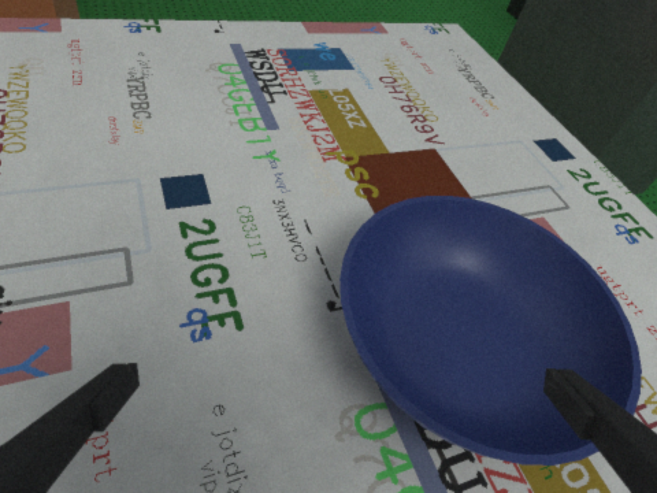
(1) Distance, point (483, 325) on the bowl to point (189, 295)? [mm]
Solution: 127
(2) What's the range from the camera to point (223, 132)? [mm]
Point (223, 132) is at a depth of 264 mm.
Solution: 264
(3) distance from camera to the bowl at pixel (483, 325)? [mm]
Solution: 203
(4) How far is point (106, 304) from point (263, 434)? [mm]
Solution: 81
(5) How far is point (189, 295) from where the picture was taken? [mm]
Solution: 192
